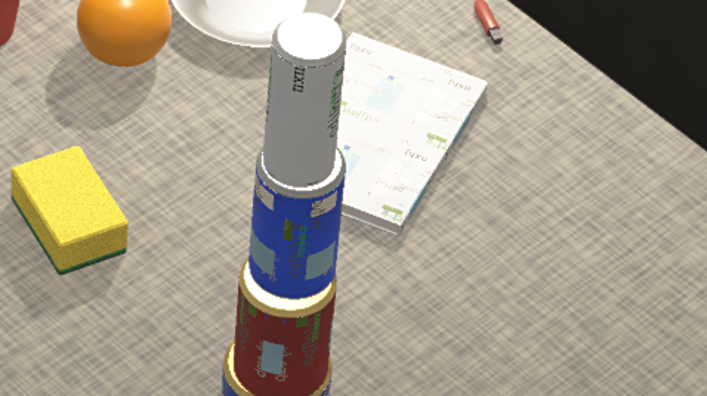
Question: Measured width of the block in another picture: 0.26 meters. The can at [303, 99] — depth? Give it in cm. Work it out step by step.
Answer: Physical size ≈ 5.3 cm
Opposite edges: (267, 96), (341, 104)
Size in the image = sqrt((341 - 267)^2 + (104 - 96)^2) = 74 px
Focal length ≈ 3850 px
Distance from the camera = focal length * physical size / size in the image = 3850 * 5.3 / 74 = 275.7 cm
